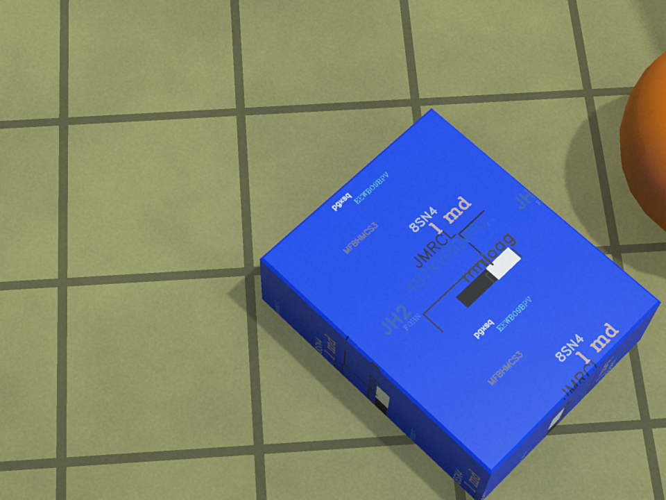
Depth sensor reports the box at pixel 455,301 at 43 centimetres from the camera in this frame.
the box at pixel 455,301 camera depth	43 centimetres
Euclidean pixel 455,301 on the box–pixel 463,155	5 centimetres
